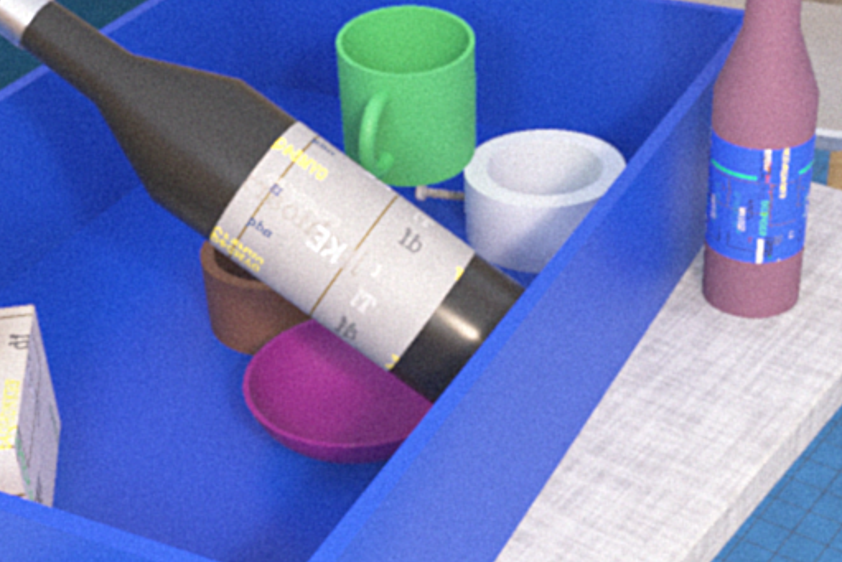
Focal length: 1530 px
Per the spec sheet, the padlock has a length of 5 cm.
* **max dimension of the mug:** 11.8 cm.
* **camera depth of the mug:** 94 cm.
